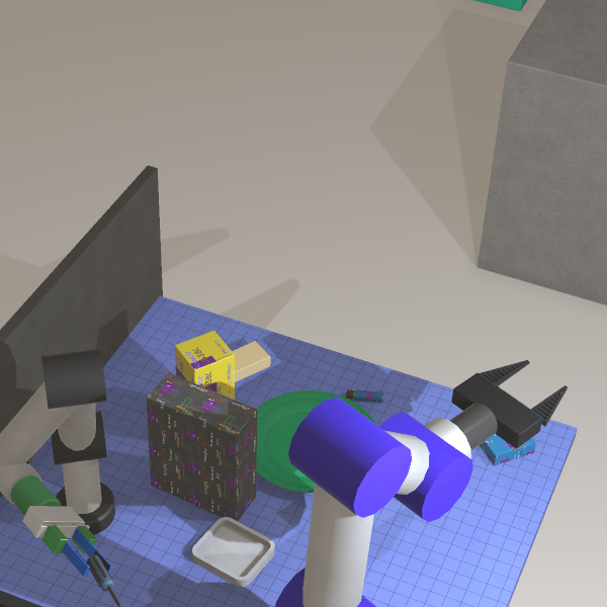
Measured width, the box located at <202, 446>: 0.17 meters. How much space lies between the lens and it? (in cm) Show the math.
Real size: about 17.0 cm (your figure)
Edge pixels: (148, 425), (255, 469)
Size in pixels = sqrt((255 - 148)^2 + (469 - 425)^2) = 116 px
Focal length: about 1430 px
Distance from the camera = focal length * real size / size in pixels = 1430 * 17.0 / 116 = 209.6 cm
